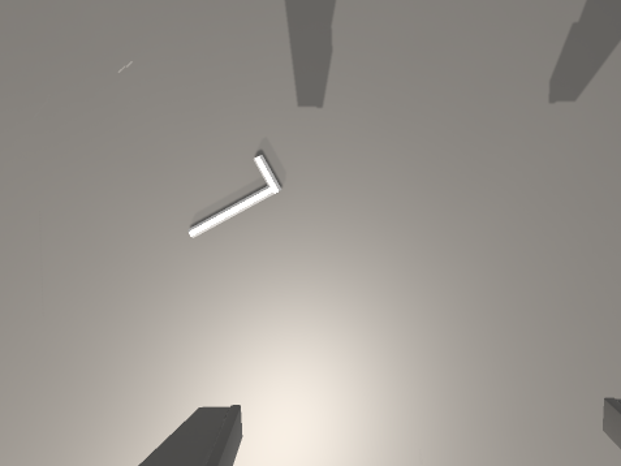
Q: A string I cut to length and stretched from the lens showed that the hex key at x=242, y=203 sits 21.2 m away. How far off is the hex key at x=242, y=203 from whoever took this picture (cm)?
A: Roughly 21.2 cm. The 21.2 m figure must have the wrong number or unit.
